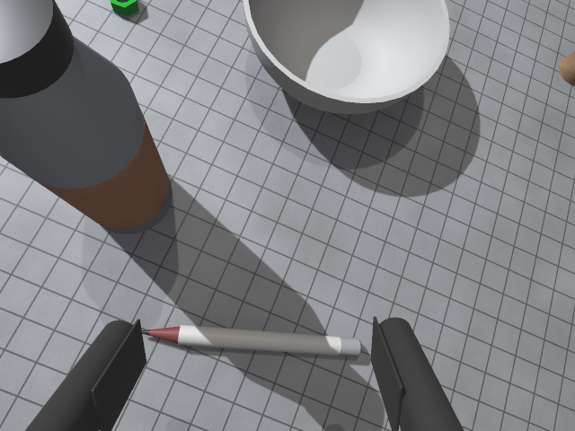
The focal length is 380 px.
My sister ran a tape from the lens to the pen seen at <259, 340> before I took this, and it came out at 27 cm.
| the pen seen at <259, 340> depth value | 27 cm |
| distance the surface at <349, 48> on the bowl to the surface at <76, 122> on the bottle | 27 cm |
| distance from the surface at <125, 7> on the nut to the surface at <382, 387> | 34 cm |
